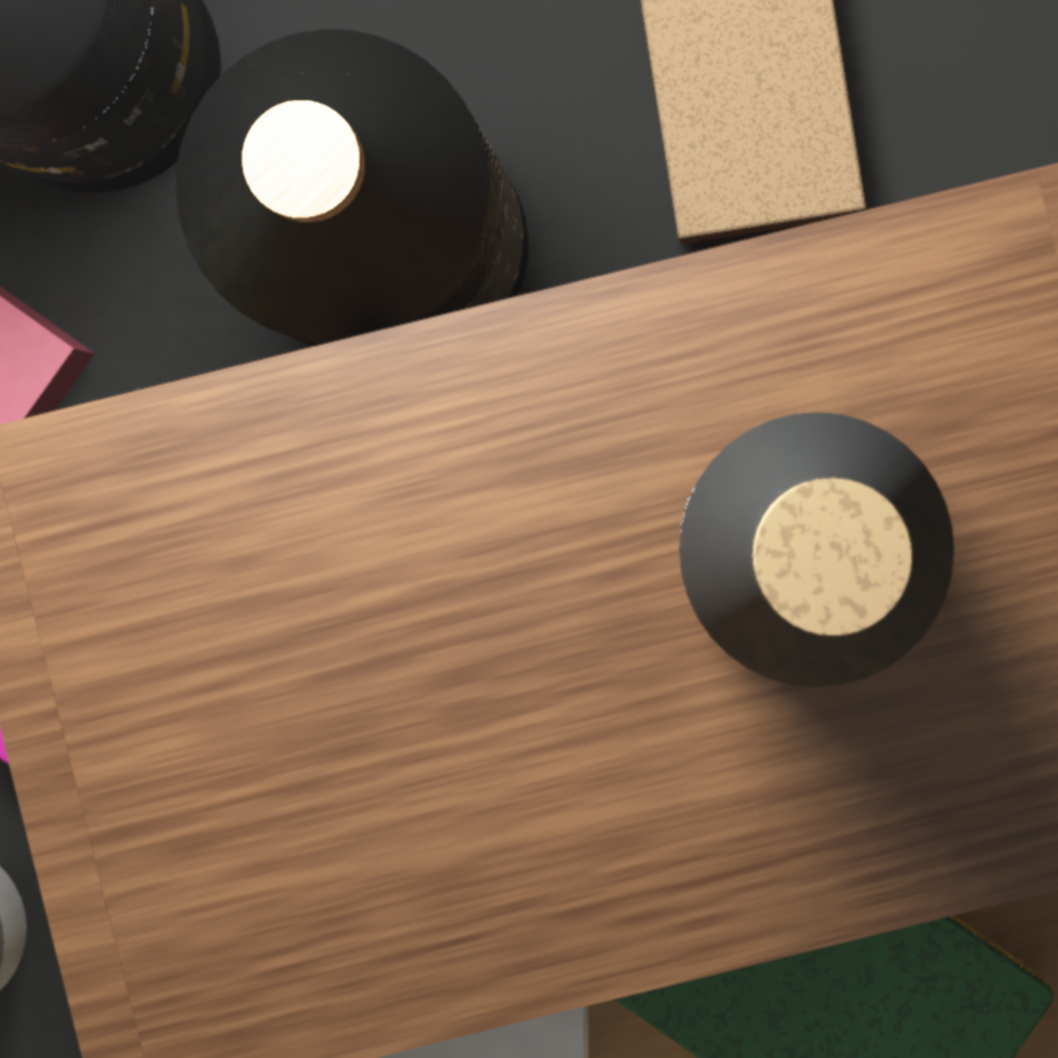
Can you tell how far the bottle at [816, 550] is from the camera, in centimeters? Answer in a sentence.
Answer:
The range from the camera to the bottle at [816, 550] is 67.8 cm.
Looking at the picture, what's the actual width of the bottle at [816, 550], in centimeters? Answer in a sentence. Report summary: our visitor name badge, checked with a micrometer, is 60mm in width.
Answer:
The bottle at [816, 550] has a width of 5.9 cm.
